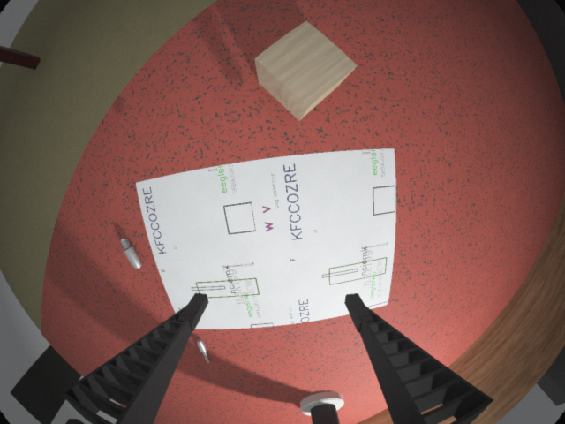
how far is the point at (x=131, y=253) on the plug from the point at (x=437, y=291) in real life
~17.4 inches
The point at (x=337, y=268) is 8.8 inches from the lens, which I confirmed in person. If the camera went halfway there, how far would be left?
That would be 4.4 inches.
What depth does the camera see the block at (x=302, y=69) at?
5 inches from the camera.
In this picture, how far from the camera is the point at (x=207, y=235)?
It's 8.2 inches away.
